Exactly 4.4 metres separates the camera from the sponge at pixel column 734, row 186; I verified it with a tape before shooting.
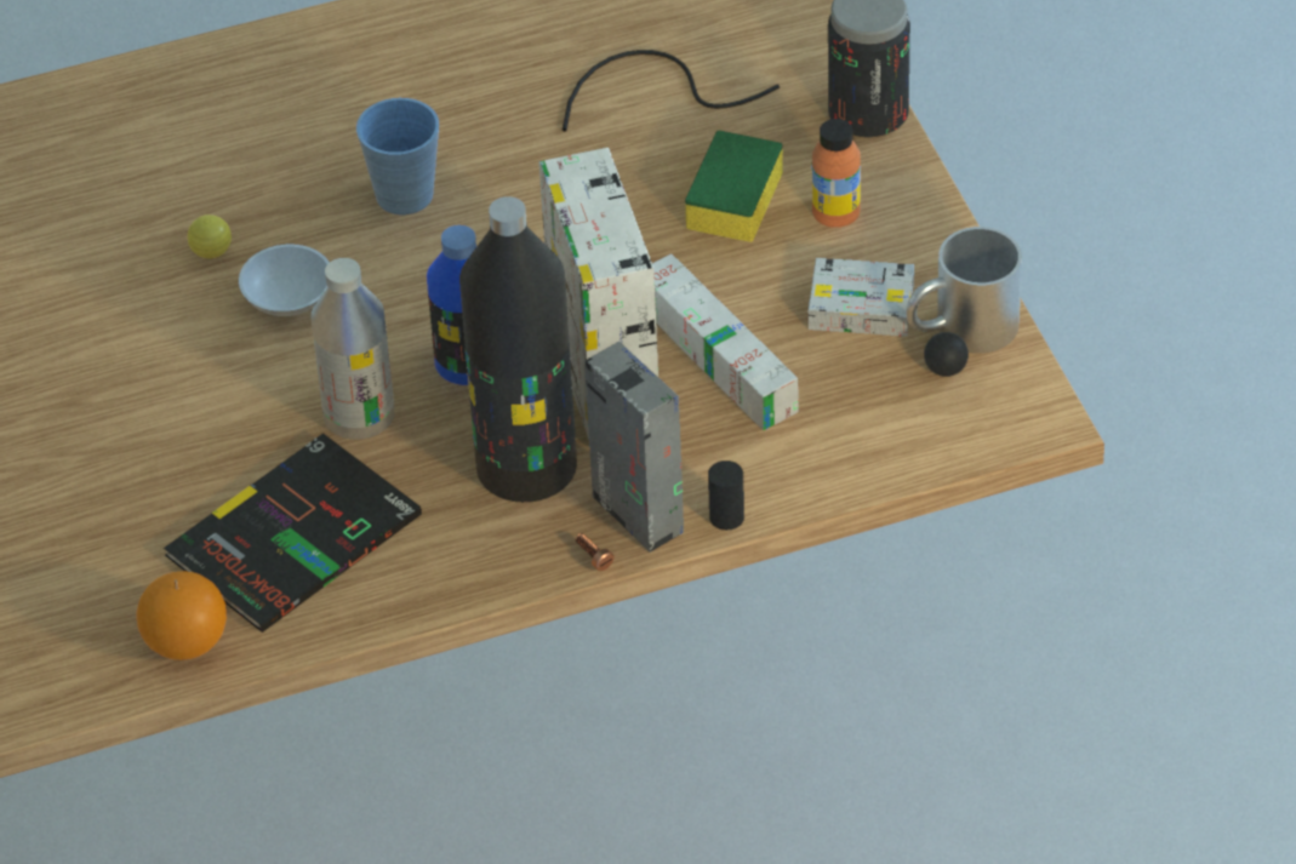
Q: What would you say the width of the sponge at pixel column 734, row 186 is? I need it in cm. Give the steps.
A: Depth = 440.0 cm (as stated)
Opposite edges: (699, 170), (769, 200)
Apparent size = √((769 − 699)² + (200 − 170)²) = 76 px
Focal length ≈ 4430 px
Physical size = depth × apparent size ÷ focal length = 440.0 × 76 ÷ 4430 = 7.5 cm
